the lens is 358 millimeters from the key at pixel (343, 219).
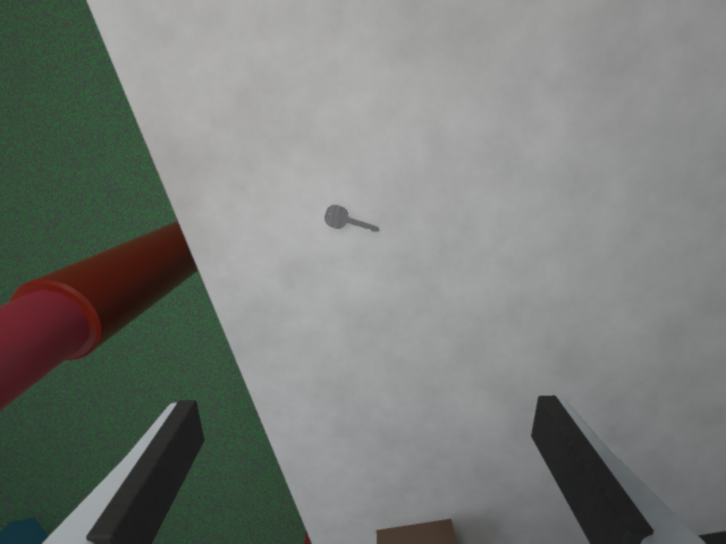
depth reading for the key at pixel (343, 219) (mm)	358
